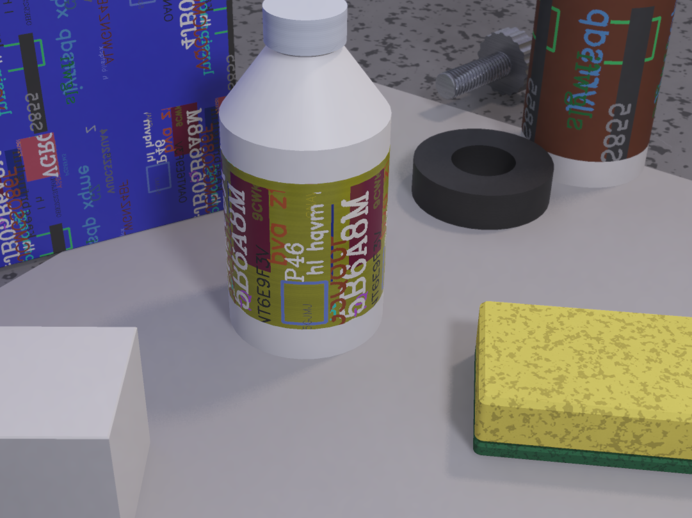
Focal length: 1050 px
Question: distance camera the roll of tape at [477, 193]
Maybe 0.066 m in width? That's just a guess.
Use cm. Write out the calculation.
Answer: Real size ≈ 6.7 cm
Opposite edges: (412, 172), (551, 186)
Size in pixels = √((551 - 412)² + (186 - 172)²) = 140 px
Depth = focal length × real size / size in pixels = 1050 × 6.7 / 140 = 50.2 cm
